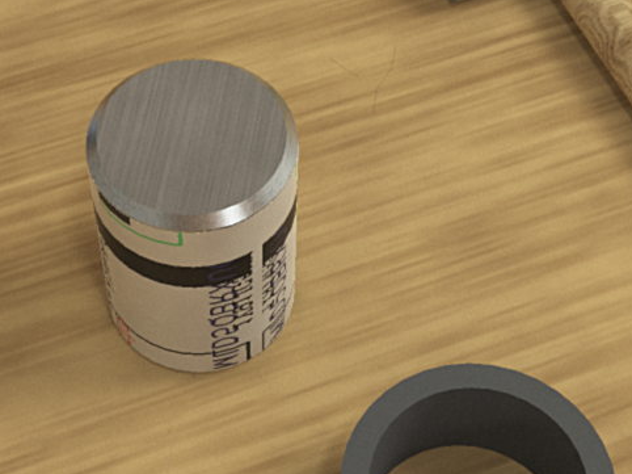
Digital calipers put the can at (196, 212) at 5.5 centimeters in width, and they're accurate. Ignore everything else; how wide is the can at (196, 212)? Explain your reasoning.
Real span = 5.5 cm, as given
So the width is 5.5 cm.
